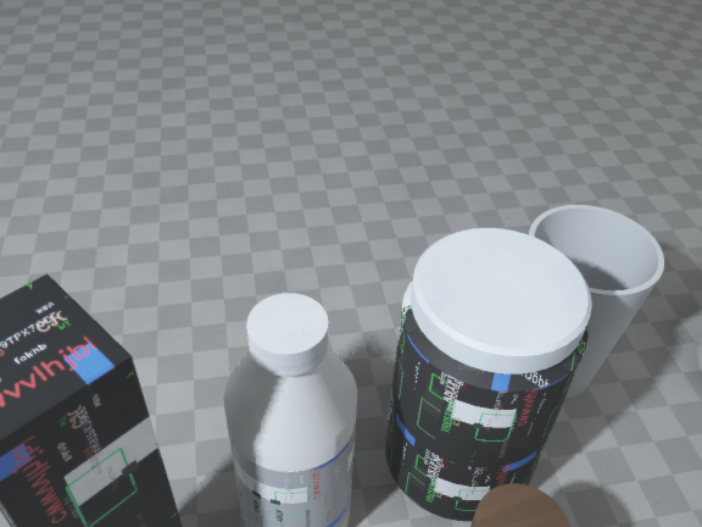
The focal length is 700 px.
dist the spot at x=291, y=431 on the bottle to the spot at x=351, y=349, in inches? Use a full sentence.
As the crow flies, the spot at x=291, y=431 on the bottle to the spot at x=351, y=349 is 6.8 inches.

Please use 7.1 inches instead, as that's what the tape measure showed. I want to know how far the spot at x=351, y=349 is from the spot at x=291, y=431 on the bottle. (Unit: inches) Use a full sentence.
The 3D distance between the spot at x=291, y=431 on the bottle and the spot at x=351, y=349 comes to 7.1 inches.

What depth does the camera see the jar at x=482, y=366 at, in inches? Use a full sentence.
The scene depth at the jar at x=482, y=366 is 11.2 inches.

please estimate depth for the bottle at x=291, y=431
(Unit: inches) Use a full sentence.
Measured from the camera, the bottle at x=291, y=431 is 11 inches away.

